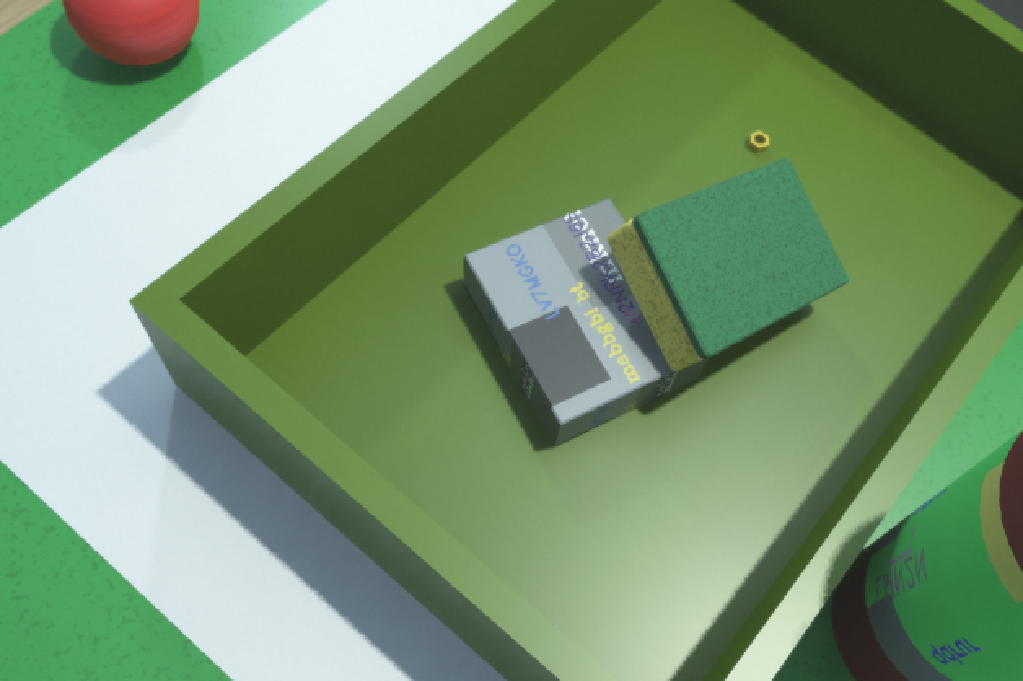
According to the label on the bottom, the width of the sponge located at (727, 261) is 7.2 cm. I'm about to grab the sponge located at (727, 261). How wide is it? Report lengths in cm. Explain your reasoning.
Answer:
Real span ~ 7.2 cm (given)
Answer: 7.2 cm
